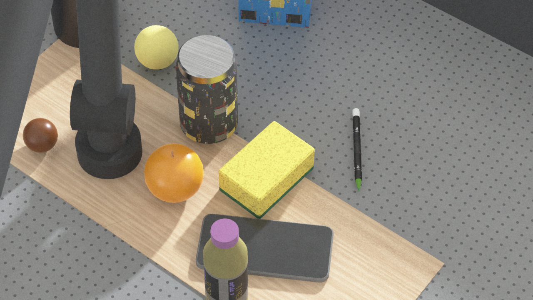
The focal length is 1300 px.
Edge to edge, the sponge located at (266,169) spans 8 cm.
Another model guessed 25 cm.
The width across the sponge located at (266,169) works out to 8 cm.
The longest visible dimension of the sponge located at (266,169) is 11 cm.
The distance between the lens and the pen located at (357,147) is 161 cm.
